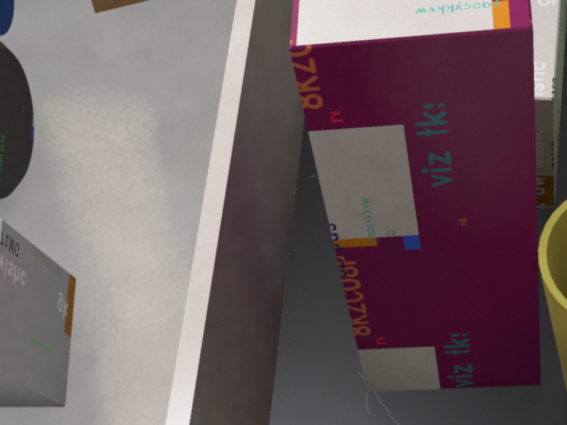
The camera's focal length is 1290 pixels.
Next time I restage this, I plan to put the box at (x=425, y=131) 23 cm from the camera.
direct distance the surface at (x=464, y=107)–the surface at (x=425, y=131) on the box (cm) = 1.7
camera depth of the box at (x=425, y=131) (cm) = 43.9
